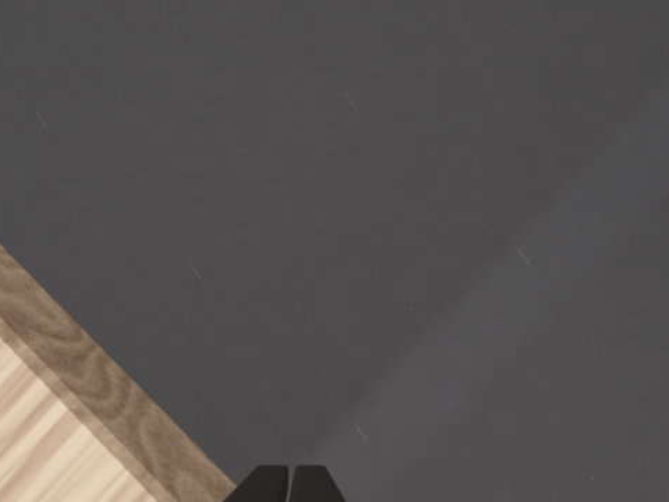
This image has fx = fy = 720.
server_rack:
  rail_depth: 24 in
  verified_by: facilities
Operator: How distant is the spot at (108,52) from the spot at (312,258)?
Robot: Roughly 14.2 in in a straight line.
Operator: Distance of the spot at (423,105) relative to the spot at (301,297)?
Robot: Roughly 10.4 in in a straight line.
